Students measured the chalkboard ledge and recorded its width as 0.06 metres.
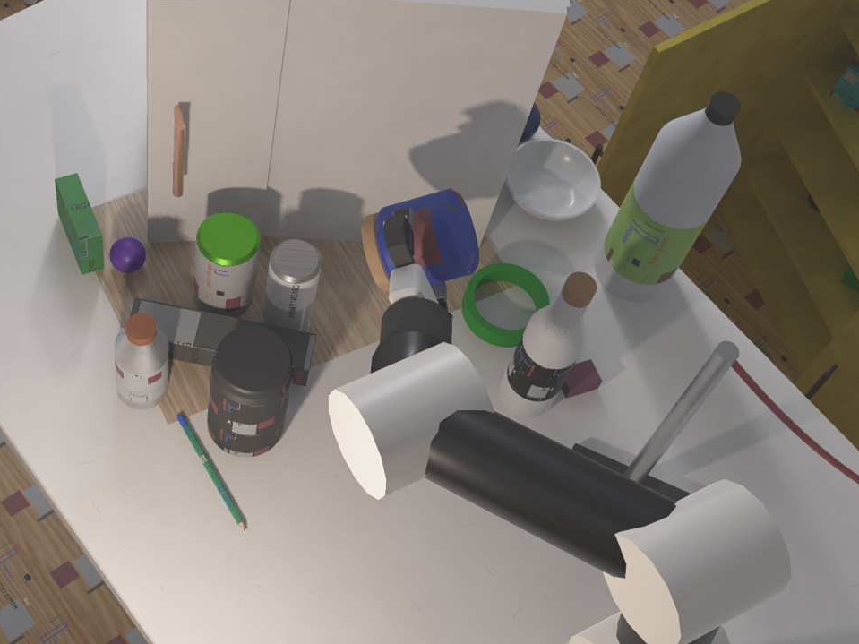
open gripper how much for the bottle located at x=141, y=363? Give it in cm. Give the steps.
Distance from the camera ≈ 140.0 cm
Endpoints: (115, 360), (167, 360)
Span in pixels = 167 - 115 = 52 px
Focal length ≈ 1410 px
Real span = distance from the camera × span in pixels / focal length = 140.0 × 52 / 1410 = 5.2 cm
